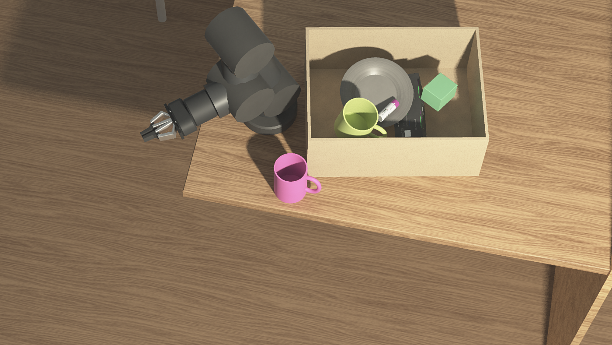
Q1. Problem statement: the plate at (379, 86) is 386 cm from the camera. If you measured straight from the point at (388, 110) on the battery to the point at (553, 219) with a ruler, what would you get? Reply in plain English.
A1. 57 cm

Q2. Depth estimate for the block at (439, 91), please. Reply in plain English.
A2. Depth: 381 cm.

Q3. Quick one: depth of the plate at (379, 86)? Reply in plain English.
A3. No need to estimate: it's 386 cm.

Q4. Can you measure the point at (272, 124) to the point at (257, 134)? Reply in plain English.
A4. 6 cm

